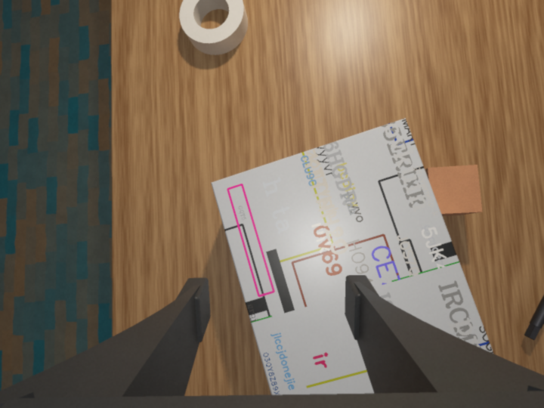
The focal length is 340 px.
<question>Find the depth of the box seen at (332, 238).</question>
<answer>About 22.1 cm</answer>
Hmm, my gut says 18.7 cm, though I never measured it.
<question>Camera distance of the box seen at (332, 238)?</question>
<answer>About 22.1 cm</answer>
